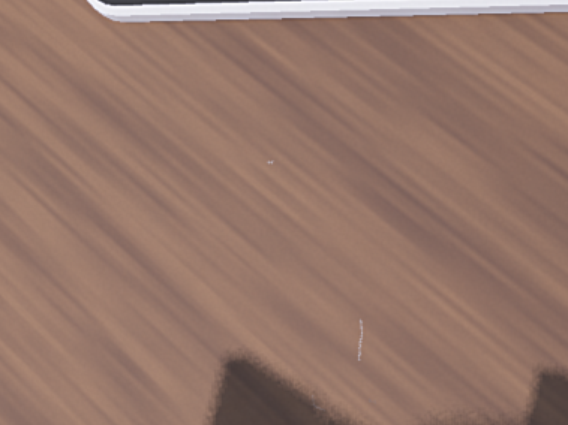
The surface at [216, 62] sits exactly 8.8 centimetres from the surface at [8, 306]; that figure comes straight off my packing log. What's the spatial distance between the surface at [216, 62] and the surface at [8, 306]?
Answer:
8.8 centimetres
